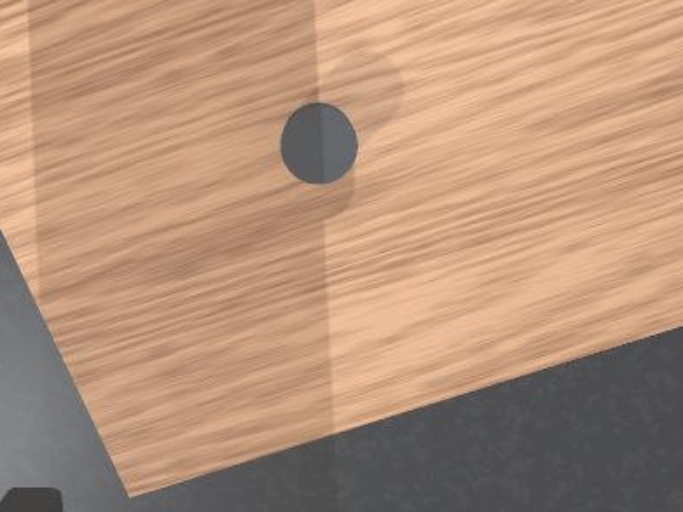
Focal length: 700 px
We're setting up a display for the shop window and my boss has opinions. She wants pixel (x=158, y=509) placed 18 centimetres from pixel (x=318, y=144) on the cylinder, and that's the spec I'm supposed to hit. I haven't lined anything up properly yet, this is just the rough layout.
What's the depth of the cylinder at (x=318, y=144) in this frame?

Depth: 33.1 centimetres.

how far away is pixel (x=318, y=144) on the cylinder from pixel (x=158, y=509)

I'd say 24.4 centimetres.

